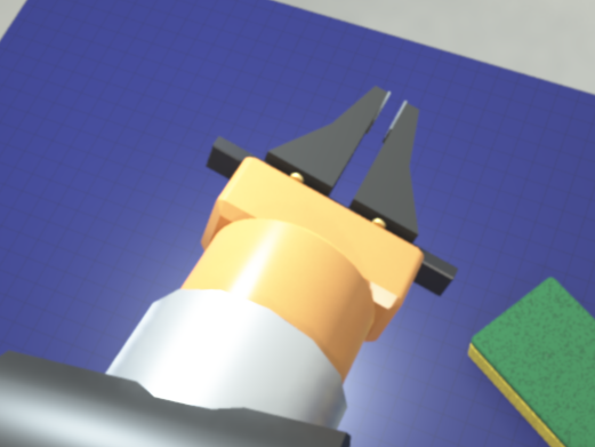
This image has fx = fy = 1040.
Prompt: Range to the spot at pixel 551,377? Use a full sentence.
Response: The camera is separated from the spot at pixel 551,377 by 578 millimeters.

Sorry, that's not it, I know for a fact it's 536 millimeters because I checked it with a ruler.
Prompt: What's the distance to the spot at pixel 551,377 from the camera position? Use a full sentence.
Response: The camera sees the spot at pixel 551,377 at a depth of 536 millimeters.

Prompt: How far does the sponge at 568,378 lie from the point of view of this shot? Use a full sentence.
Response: Along the camera's viewing axis, the sponge at 568,378 is 535 millimeters out.

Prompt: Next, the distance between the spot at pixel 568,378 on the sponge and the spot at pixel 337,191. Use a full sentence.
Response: The distance from the spot at pixel 568,378 on the sponge to the spot at pixel 337,191 is 174 millimeters.

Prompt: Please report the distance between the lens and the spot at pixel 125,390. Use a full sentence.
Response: Along the camera's viewing axis, the spot at pixel 125,390 is 269 millimeters out.

